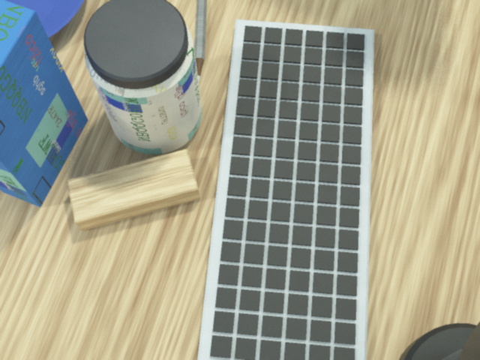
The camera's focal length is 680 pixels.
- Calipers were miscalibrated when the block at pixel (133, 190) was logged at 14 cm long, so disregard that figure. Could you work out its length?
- 10.4 cm.
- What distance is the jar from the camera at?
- 48.2 cm.
